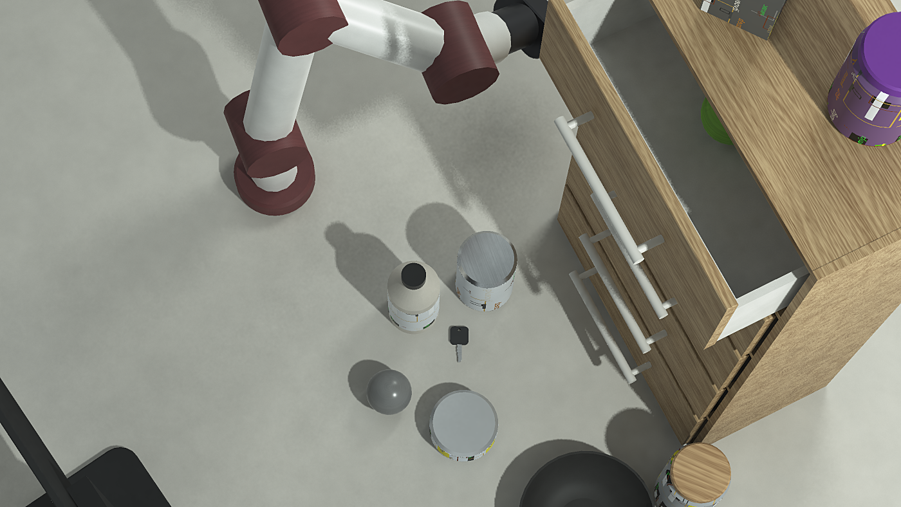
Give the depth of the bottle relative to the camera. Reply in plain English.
The bottle sits about 2.18 m away.

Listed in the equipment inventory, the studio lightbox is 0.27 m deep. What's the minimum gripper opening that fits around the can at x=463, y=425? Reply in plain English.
Around 0.08 m, I'd say.

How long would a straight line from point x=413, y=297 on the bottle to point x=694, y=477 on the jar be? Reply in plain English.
The distance is about 0.4 m.

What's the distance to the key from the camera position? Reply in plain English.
I'd say 2.29 m.

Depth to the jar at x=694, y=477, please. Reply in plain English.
The jar at x=694, y=477 sits about 2.1 m away.

